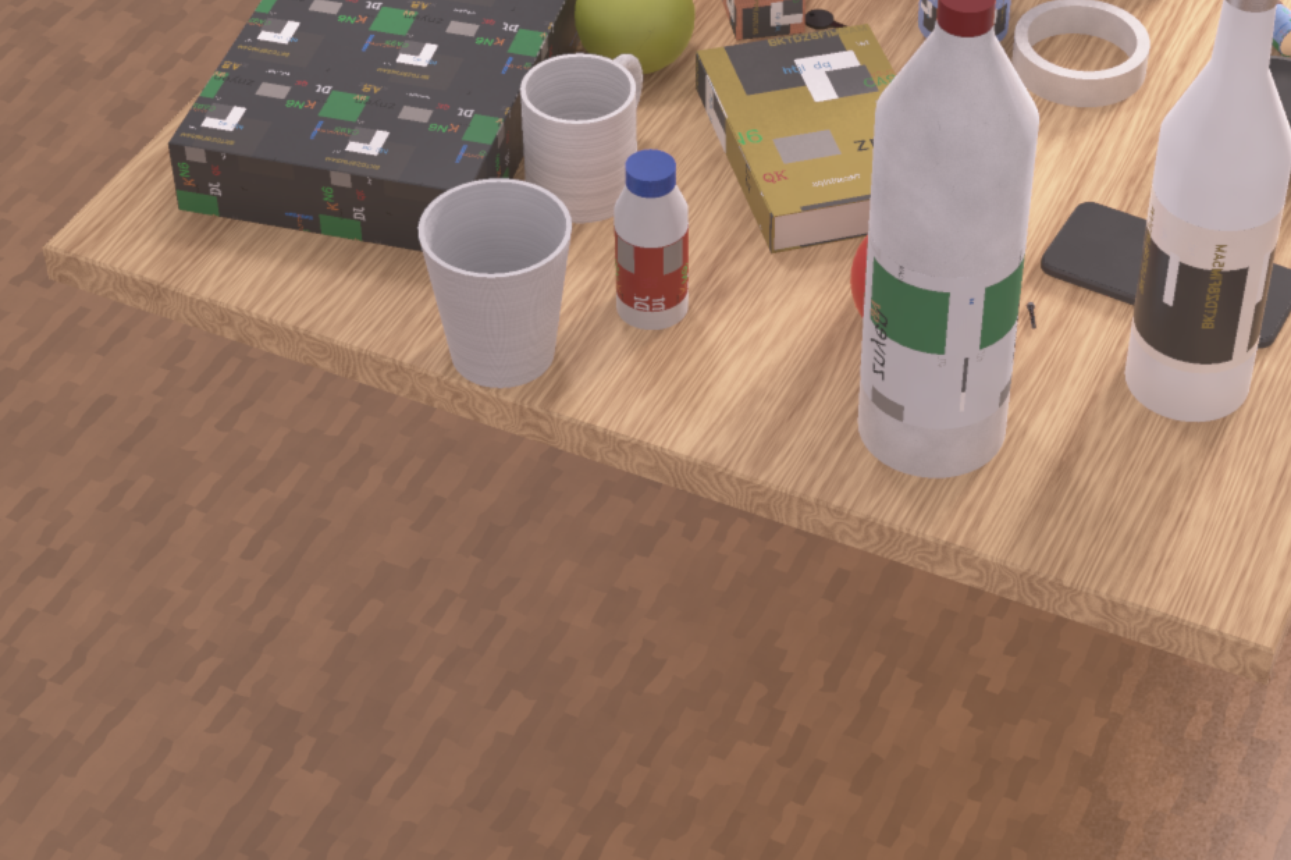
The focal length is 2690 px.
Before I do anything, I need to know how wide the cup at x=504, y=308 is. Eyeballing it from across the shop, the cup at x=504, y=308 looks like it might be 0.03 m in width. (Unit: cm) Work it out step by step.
Distance from the camera ≈ 155.2 cm
Edge pixels: (435, 299), (566, 264)
Size in the image = √((566 - 435)² + (299 - 264)²) = 136 px
Physical size = distance from the camera × size in the image / focal length = 155.2 × 136 / 2690 = 7.8 cm
